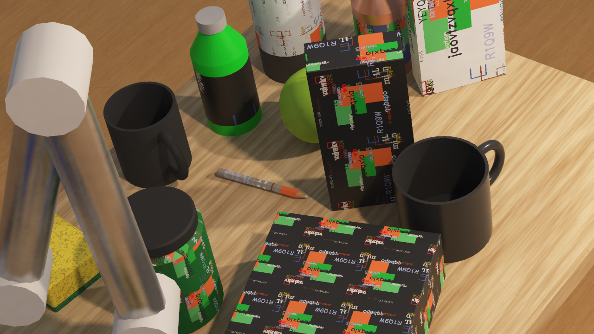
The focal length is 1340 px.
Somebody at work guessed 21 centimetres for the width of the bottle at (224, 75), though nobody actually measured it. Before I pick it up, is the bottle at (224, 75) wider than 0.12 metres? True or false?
False
